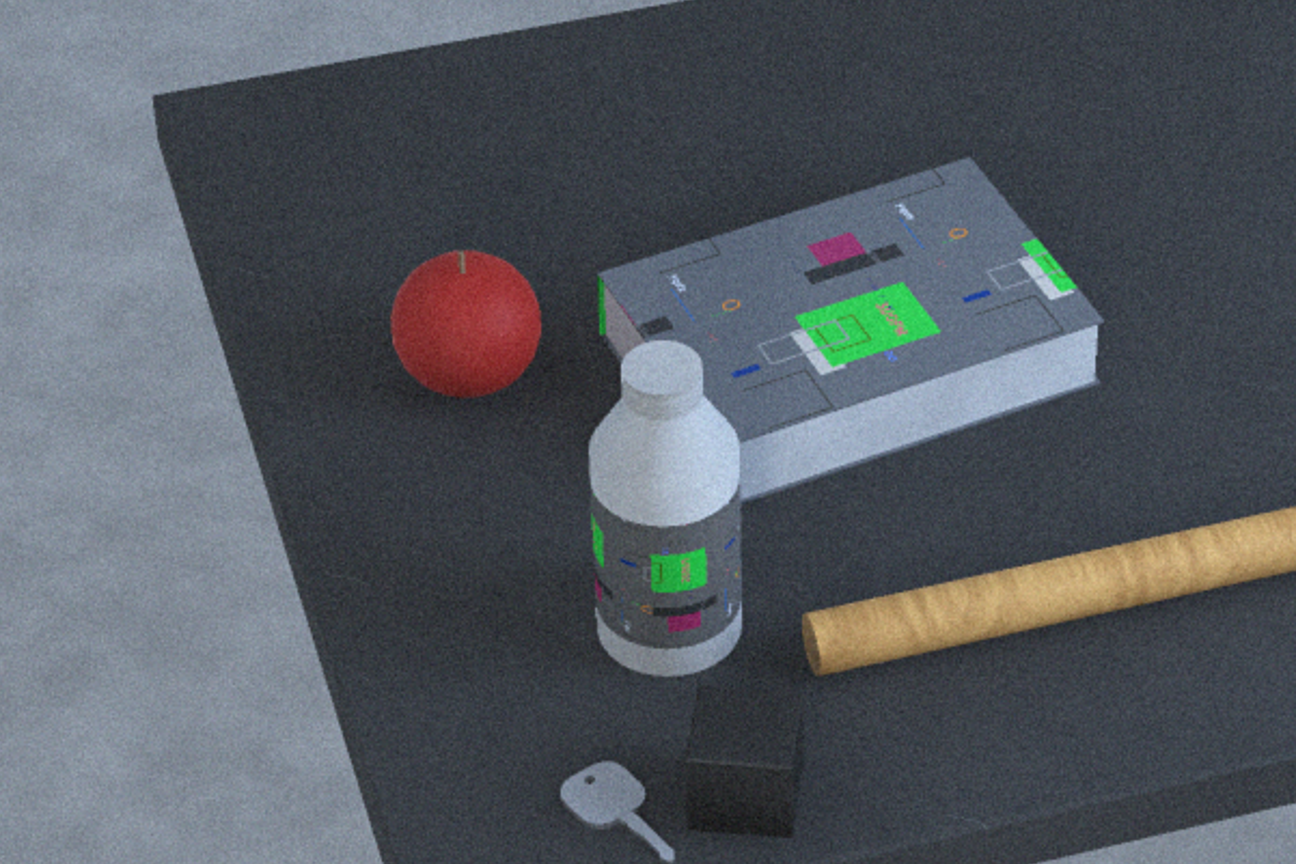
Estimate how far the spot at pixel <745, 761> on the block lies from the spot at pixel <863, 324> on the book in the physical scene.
About 0.25 m
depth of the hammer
About 1.68 m
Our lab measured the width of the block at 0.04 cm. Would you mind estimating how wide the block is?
It looks closer to 0.04 m, so I'd double-check that 0.04 cm.
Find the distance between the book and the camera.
About 1.75 m
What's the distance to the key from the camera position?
About 1.6 m
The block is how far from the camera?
About 1.57 m
